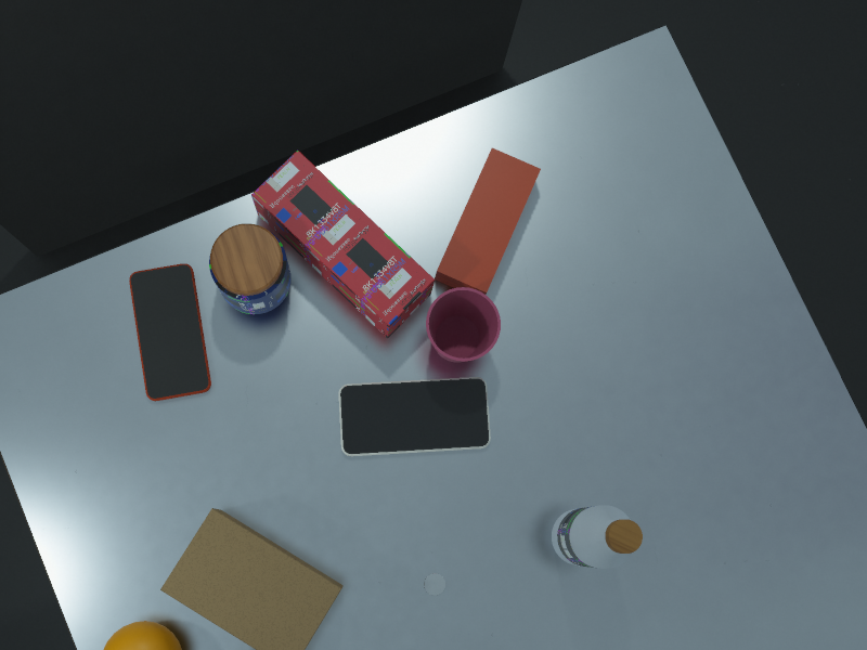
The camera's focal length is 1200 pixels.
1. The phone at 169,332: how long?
0.141 m
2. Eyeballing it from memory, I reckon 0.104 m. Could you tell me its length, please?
0.141 m
